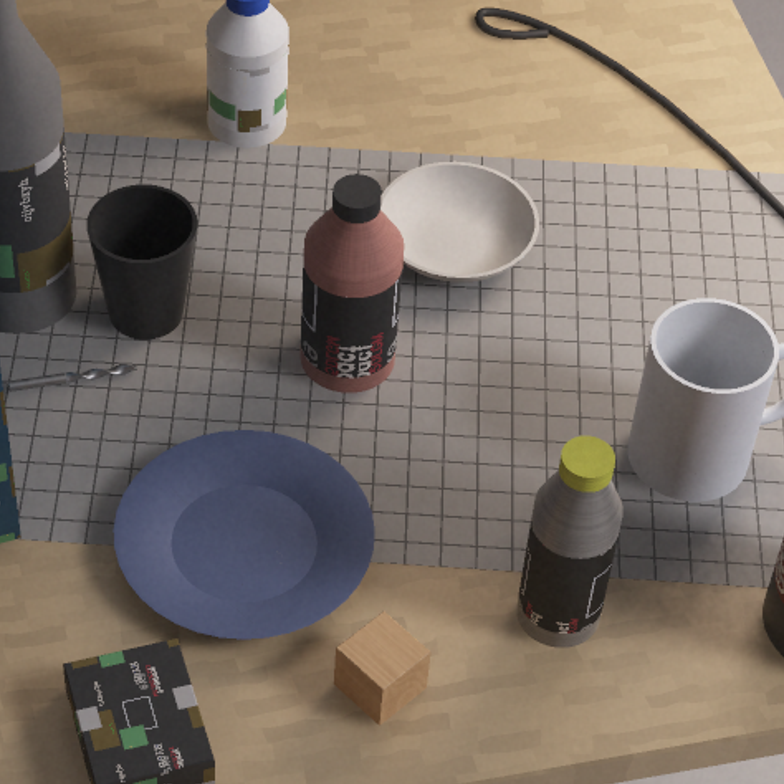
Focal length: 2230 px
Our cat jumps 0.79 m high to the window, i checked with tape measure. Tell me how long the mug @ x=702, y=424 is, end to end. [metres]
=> 0.13
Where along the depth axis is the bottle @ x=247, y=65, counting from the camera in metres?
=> 1.55
